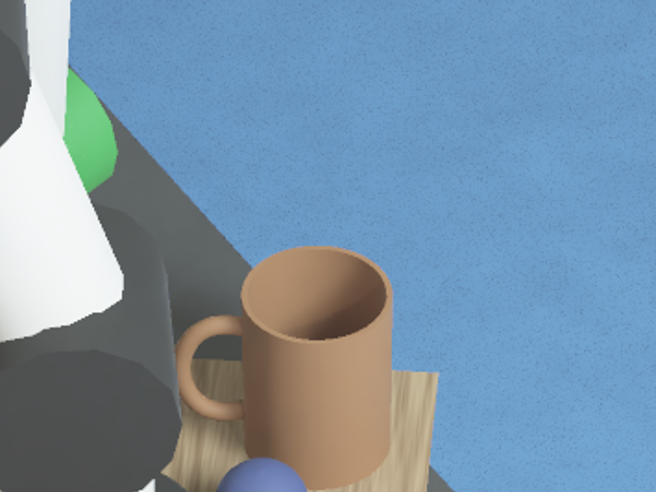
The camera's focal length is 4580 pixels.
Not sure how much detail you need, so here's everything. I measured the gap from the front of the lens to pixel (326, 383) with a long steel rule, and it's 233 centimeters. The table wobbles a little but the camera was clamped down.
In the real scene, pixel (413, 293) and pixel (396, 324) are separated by 4 centimeters, point to point.
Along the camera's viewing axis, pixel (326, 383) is 233 centimeters out.
